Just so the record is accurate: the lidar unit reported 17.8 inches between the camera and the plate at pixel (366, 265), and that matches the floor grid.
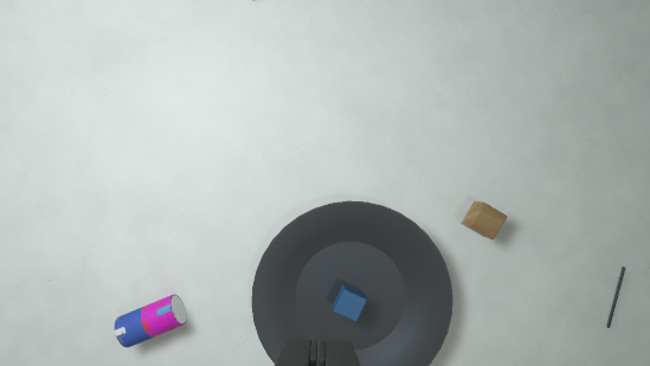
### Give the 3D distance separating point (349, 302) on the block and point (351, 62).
10.2 inches

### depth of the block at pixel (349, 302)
16.7 inches

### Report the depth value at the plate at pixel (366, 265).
17.8 inches

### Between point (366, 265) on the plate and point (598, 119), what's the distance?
11.9 inches

